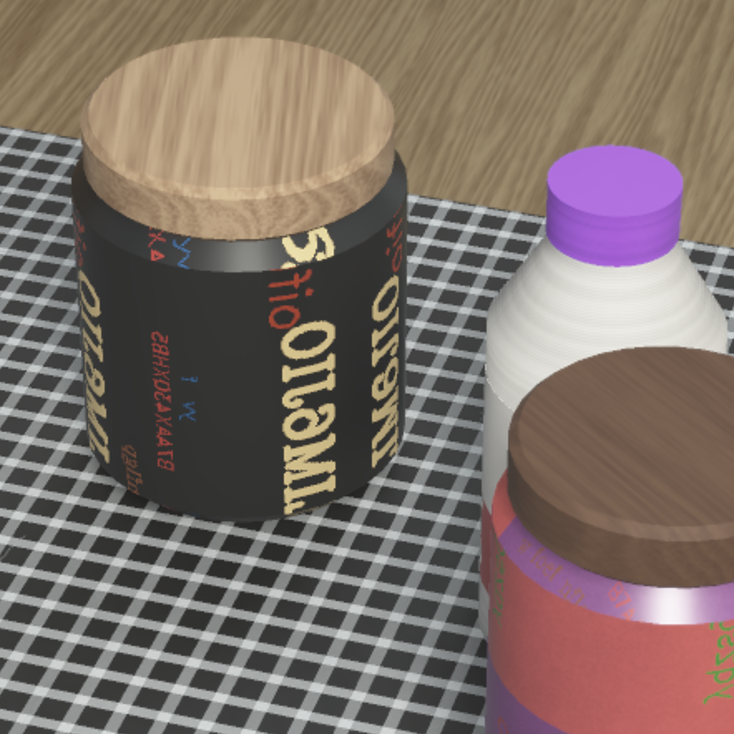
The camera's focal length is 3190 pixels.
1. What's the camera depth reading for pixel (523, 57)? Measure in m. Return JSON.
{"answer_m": 2.658}
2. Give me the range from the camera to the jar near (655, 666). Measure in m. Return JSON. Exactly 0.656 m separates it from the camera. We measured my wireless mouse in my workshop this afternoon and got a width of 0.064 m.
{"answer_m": 0.656}
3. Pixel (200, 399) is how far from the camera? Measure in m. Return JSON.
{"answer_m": 0.834}
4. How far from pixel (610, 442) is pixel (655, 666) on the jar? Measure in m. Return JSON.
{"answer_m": 0.048}
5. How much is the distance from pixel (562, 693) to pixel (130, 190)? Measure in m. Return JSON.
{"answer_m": 0.208}
